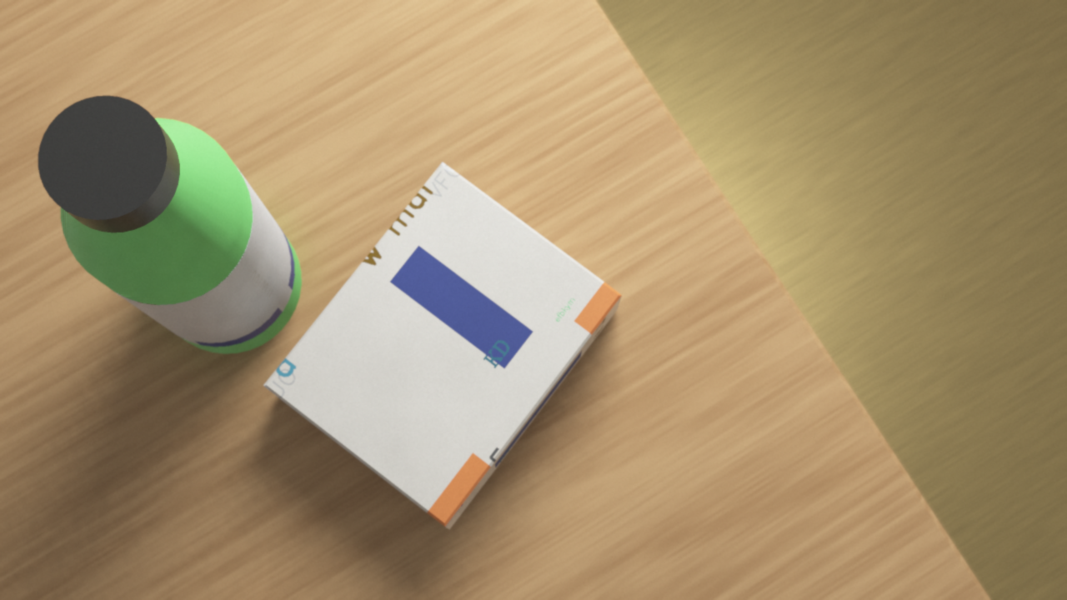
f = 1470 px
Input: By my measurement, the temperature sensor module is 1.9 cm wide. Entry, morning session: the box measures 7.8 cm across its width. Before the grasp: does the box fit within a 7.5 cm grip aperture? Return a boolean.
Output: false
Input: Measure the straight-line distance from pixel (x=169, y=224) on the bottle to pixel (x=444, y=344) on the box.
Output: 12.6 cm
